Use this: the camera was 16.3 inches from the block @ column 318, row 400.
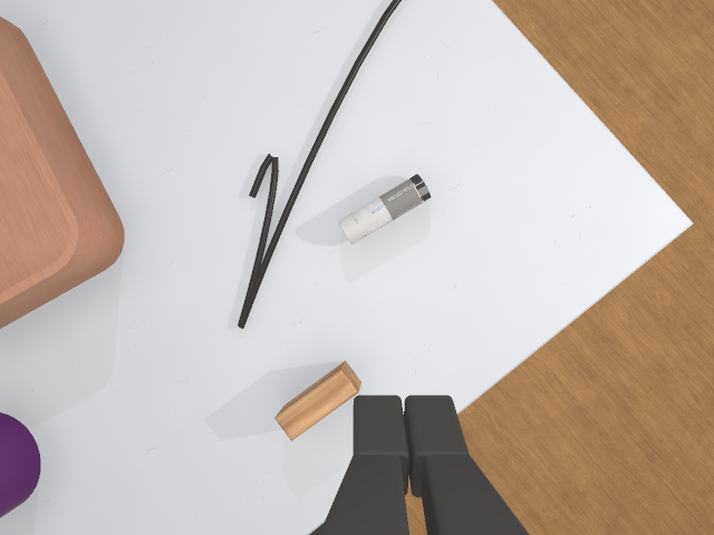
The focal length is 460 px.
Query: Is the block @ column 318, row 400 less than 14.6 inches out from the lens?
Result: no
